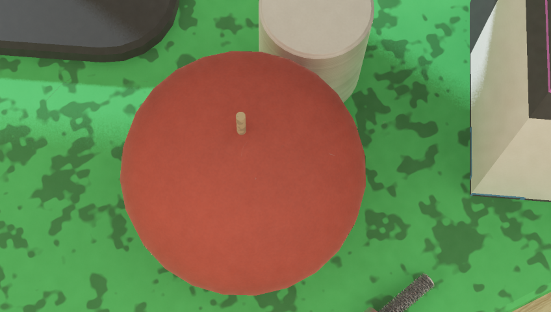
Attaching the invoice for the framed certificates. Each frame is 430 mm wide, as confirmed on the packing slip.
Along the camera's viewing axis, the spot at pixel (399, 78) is 316 mm out.
